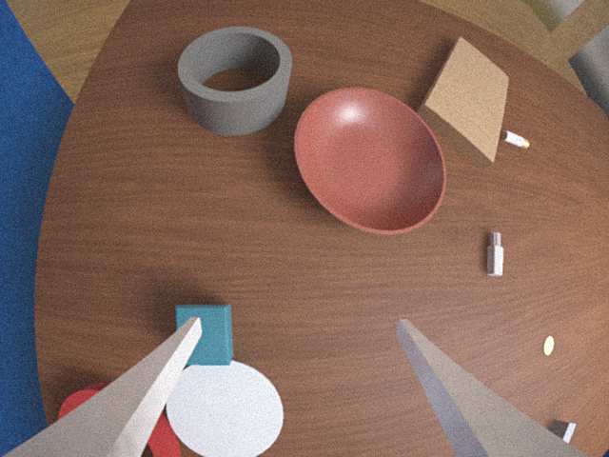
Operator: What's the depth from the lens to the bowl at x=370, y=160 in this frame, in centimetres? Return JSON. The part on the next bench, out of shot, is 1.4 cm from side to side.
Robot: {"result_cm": 24.9}
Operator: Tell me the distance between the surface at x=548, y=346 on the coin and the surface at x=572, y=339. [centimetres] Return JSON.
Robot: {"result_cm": 8.1}
